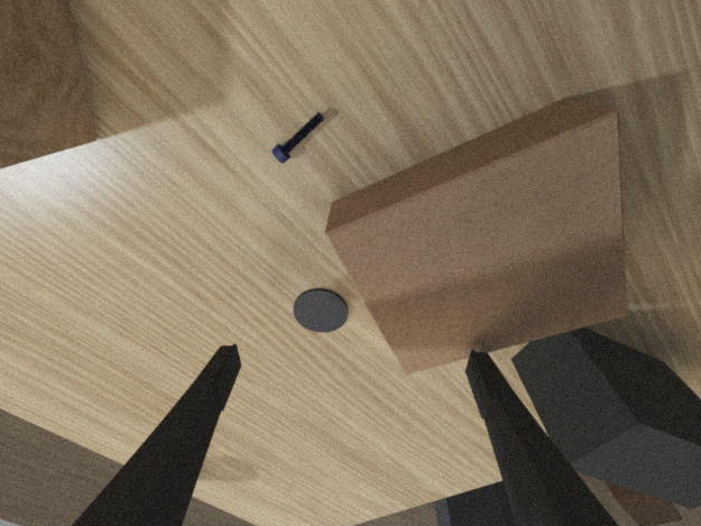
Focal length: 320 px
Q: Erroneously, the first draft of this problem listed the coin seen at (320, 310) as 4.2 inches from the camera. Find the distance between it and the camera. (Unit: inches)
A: 5.5
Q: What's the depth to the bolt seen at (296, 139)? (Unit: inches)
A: 4
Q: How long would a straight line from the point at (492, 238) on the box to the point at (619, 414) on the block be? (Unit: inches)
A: 2.9
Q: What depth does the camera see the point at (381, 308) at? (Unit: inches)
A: 4.2
